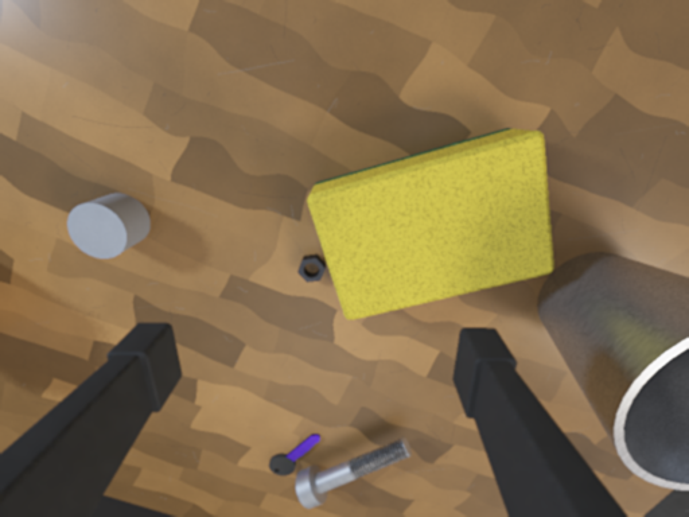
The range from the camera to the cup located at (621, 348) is 13 centimetres.
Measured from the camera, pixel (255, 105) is 16.6 centimetres away.
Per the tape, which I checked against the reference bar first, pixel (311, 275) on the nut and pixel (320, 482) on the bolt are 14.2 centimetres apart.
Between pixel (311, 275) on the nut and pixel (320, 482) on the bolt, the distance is 14.2 centimetres.
